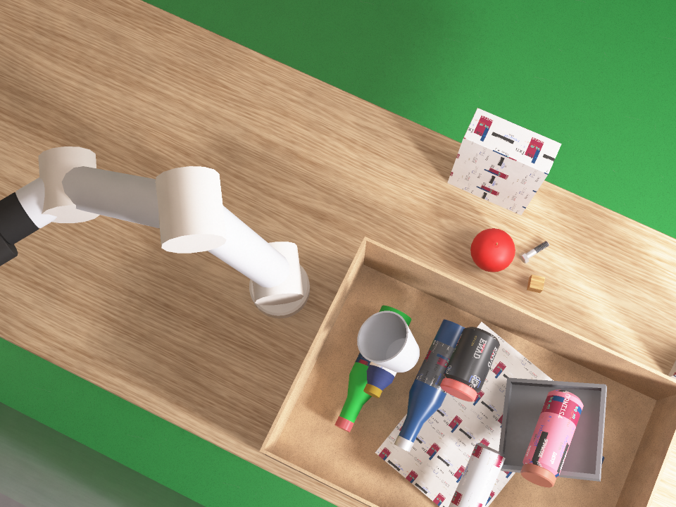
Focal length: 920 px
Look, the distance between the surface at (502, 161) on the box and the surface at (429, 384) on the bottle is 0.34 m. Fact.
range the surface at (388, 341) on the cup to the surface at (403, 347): 0.09 m
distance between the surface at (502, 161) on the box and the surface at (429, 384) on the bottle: 0.34 m
